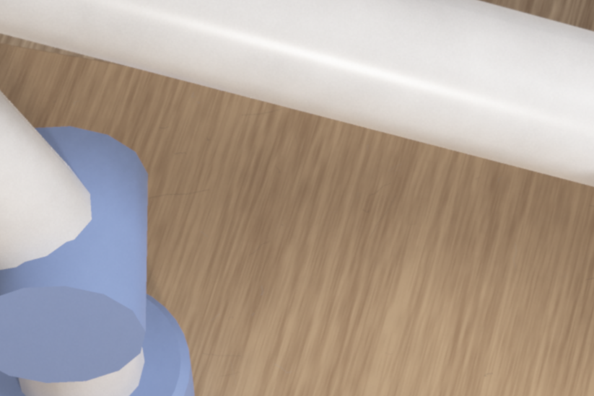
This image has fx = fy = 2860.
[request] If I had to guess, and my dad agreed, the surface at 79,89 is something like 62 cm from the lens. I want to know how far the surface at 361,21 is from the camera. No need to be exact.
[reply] 107 cm
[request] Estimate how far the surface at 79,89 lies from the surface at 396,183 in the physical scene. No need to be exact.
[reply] 17 cm
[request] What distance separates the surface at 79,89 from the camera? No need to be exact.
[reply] 146 cm
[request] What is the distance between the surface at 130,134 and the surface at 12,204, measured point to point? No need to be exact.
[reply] 27 cm
